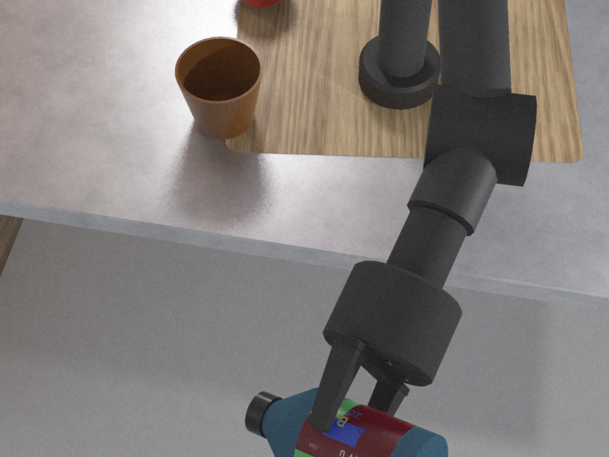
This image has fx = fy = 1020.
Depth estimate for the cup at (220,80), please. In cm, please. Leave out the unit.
109.2
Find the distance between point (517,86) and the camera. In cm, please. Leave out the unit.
111.2
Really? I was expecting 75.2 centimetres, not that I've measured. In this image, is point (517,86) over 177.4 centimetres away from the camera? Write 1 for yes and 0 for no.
0
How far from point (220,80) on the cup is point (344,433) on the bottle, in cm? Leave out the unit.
54.4
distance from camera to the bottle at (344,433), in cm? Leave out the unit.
64.5
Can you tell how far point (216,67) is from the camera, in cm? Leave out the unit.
107.8
